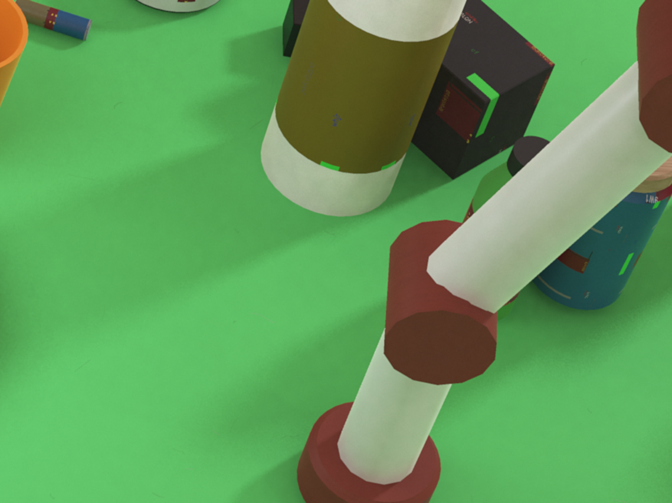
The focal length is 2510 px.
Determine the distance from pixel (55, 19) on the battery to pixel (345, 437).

Around 0.38 m, point to point.

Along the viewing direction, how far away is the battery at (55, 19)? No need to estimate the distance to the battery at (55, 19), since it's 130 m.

I think there's been a mix-up: it looks like 1.62 m, not 130 m.

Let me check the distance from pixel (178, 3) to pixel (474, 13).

Around 0.2 m, point to point.

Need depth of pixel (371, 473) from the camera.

That's 1.4 m.

